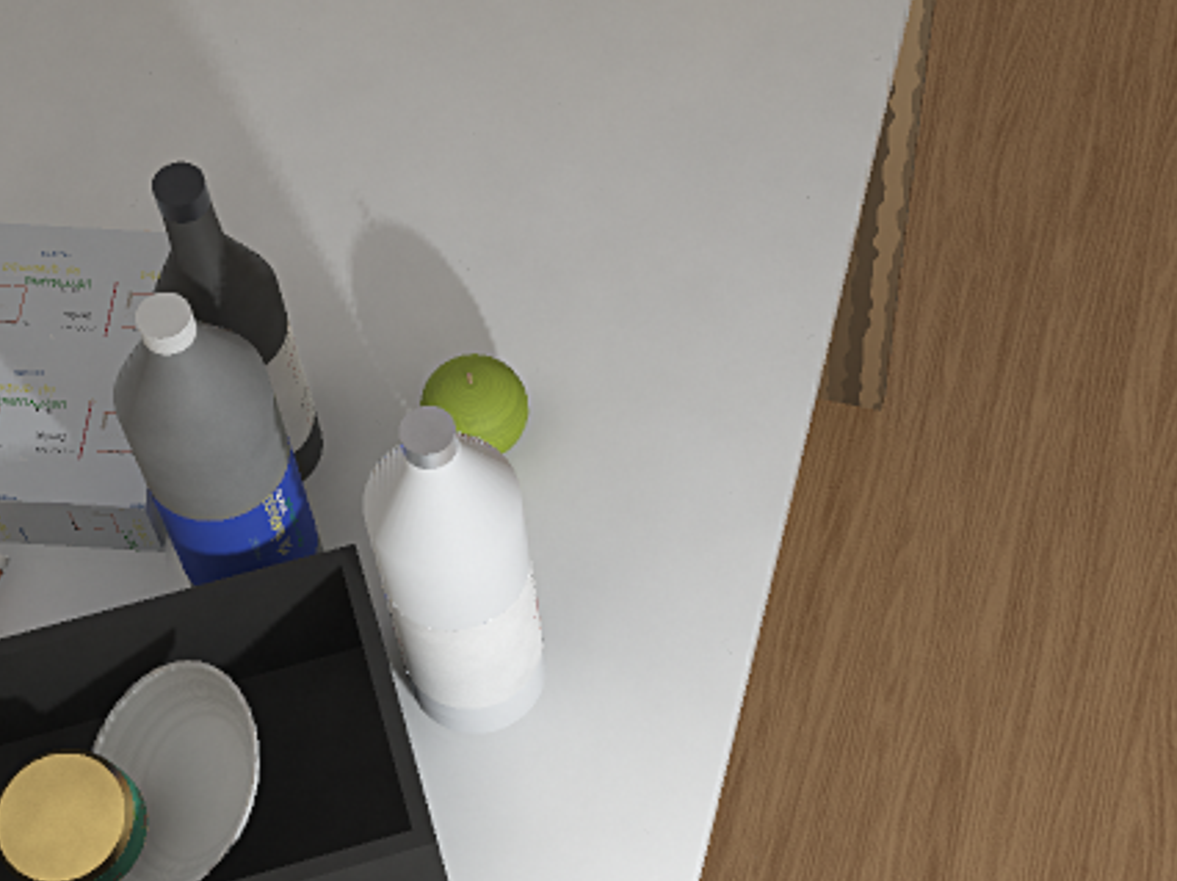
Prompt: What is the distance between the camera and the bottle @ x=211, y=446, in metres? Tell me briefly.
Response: Depth: 1.36 metres.

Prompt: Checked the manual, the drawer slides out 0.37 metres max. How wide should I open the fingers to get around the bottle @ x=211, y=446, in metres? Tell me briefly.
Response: Looks like 0.08 metres.

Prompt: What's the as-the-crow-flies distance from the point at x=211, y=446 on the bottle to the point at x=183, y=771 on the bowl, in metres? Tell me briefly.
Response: Looks like 0.22 metres.

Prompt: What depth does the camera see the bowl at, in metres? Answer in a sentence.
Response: It's 1.46 metres away.

